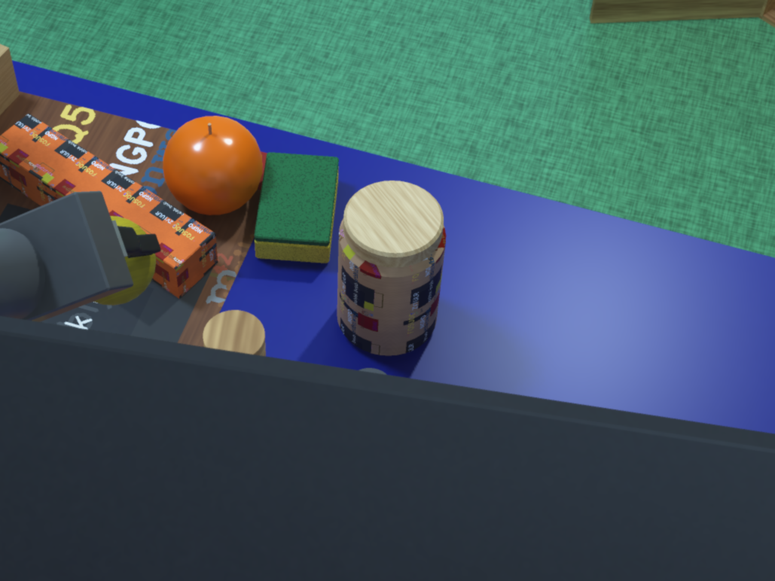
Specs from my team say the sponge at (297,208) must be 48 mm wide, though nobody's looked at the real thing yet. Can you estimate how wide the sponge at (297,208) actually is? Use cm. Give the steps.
Depth ≈ 111.0 cm
Edge pixels: (259, 203), (334, 211)
Size in pixels = √((334 − 259)² + (211 − 203)²) = 75 px
Focal length ≈ 1450 px
True size = depth × size in pixels / focal length = 111.0 × 75 / 1450 = 5.7 cm
